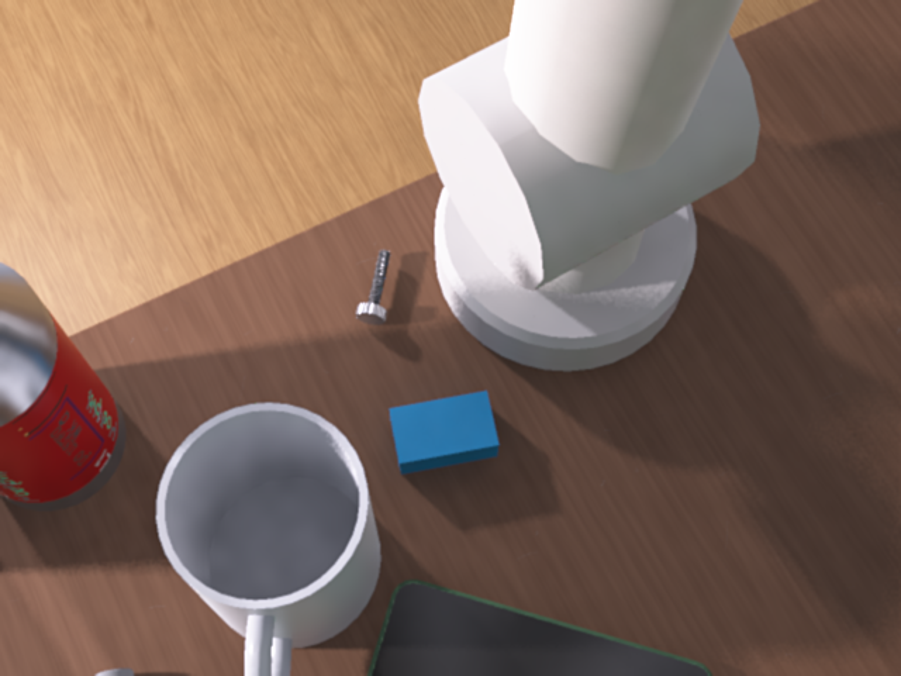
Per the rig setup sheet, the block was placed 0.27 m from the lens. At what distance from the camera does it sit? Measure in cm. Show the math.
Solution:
Distance ≈ 27.0 cm, as given
So the depth is 27.0 cm.
